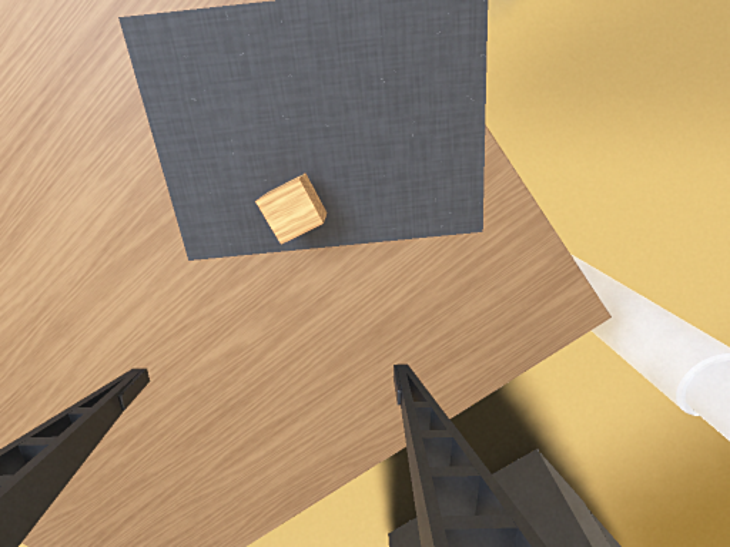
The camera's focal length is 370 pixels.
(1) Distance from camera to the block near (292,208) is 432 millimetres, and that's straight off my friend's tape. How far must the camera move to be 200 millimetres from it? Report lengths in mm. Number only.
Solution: 232
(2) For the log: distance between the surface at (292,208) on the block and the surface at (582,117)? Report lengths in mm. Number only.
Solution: 1496
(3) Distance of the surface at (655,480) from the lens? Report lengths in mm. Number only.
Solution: 2212
